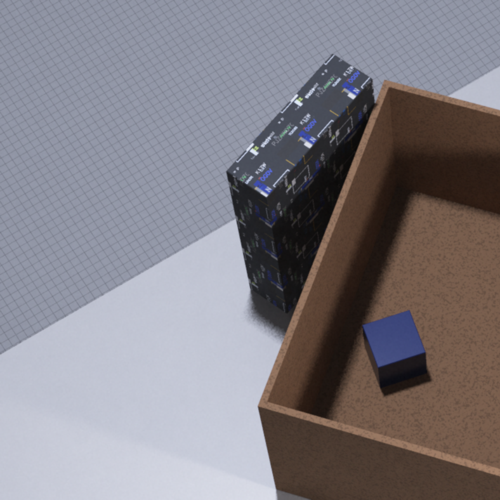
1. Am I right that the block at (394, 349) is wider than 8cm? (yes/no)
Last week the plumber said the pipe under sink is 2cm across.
No
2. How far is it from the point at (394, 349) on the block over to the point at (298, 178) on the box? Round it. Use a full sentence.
The direct distance between the point at (394, 349) on the block and the point at (298, 178) on the box works out to 23cm.
